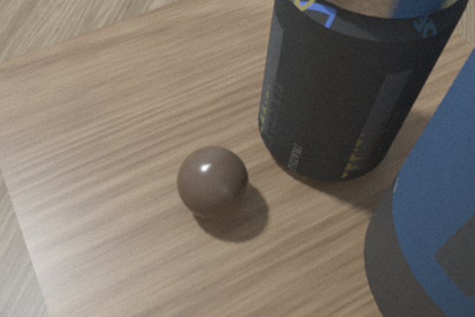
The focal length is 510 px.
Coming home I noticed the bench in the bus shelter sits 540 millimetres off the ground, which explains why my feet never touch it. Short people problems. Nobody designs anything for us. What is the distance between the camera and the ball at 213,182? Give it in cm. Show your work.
Real span ≈ 2.8 cm
Edge pixels: (177, 182), (248, 182)
Span in pixels = 248 - 177 = 71 px
Distance = focal length × real span / span in pixels = 510 × 2.8 / 71 = 20.1 cm
